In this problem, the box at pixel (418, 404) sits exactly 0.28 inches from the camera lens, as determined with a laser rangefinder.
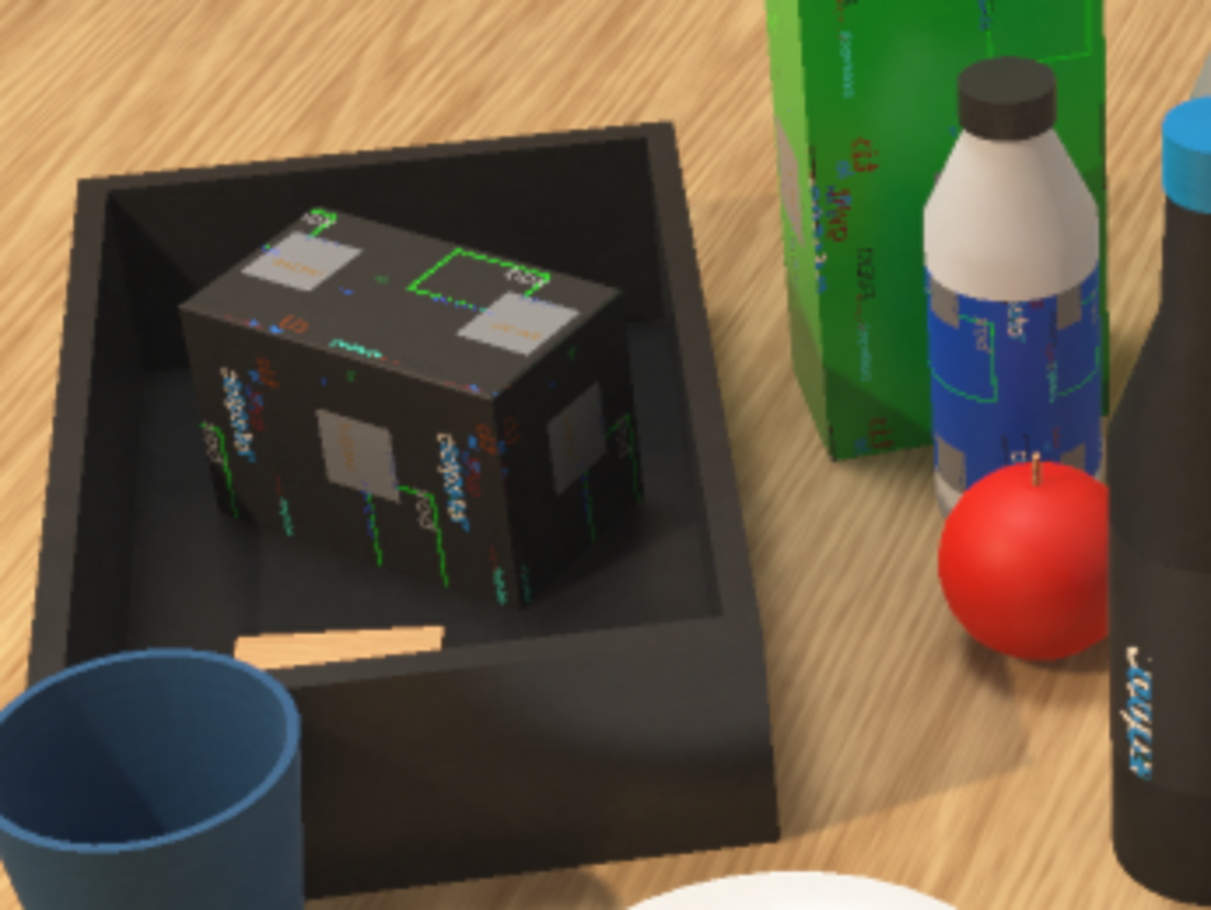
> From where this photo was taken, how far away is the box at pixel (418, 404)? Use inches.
0.28 inches can't be right. It looks like about 42.6 inches.
